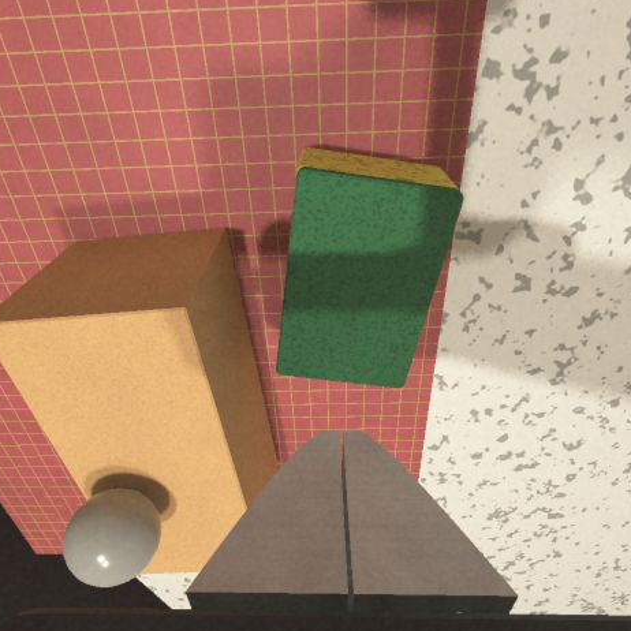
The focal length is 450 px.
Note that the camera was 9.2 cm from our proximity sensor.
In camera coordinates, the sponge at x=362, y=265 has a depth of 18.7 cm.
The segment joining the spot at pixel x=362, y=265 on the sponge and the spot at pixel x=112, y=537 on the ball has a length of 15.1 cm.
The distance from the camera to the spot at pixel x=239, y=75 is 18.7 cm.
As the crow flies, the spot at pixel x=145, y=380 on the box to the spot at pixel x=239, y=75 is 12.9 cm.
